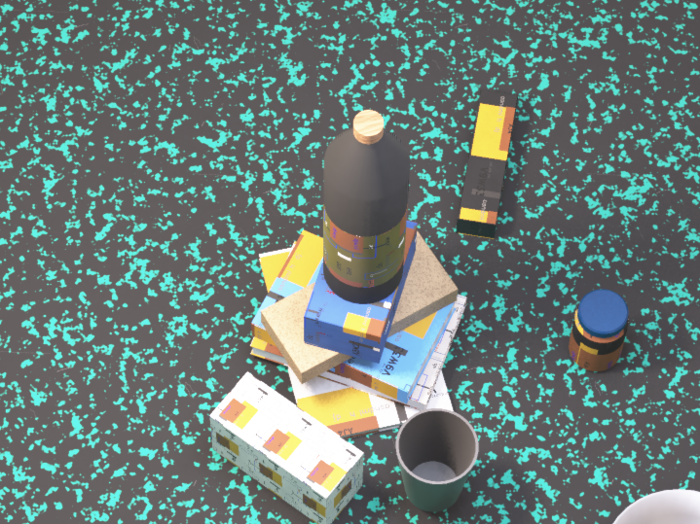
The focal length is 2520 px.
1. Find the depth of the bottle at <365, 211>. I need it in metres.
It's about 2.56 meters away.
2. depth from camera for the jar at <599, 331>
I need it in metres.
I'd estimate 2.8 meters.
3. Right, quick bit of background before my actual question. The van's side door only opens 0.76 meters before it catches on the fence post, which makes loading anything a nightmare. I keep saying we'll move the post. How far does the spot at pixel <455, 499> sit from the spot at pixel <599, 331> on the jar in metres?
Around 0.25 meters, point to point.
